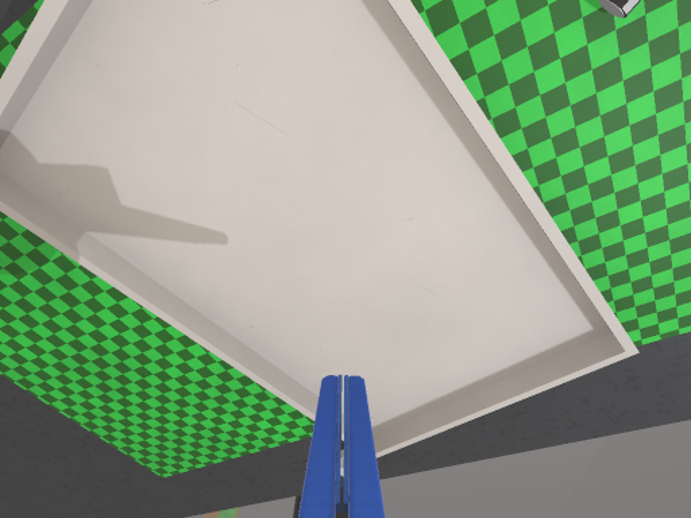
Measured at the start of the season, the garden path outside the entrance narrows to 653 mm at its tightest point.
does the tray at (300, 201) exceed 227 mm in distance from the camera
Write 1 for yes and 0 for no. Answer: 0
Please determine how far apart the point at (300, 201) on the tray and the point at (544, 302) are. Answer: 128 mm
